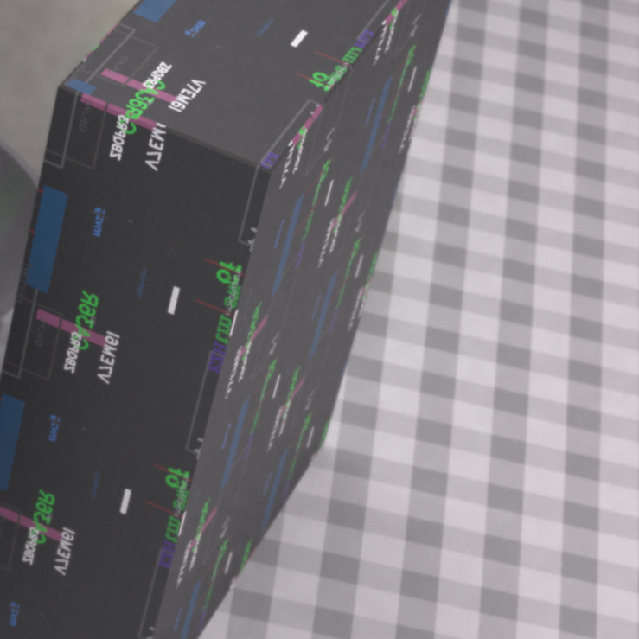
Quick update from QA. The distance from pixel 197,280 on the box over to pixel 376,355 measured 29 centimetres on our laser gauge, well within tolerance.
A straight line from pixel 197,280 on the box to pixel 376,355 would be 29 centimetres long.
